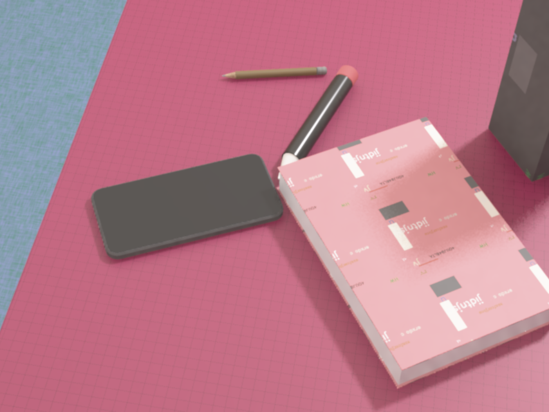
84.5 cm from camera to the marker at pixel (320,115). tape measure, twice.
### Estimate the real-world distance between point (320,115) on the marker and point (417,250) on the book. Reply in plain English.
15.2 cm

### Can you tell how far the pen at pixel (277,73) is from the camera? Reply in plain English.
88.9 cm from the camera.

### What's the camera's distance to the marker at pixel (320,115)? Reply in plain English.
The answer is 84.5 cm.

